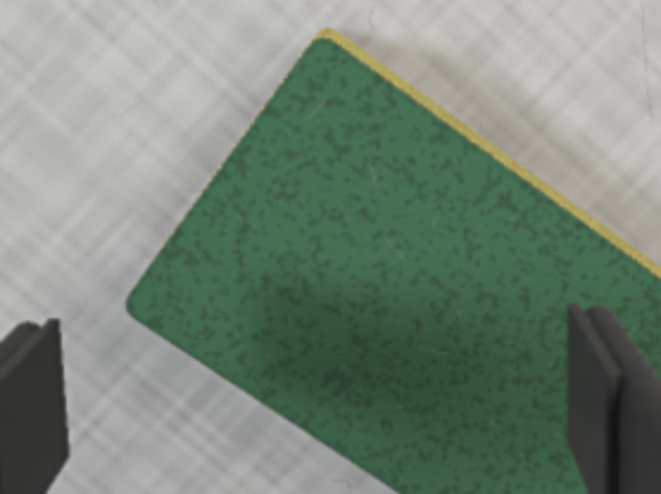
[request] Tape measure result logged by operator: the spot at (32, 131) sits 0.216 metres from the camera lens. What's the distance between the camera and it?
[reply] 0.216 metres
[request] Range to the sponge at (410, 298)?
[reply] Approx. 0.185 metres
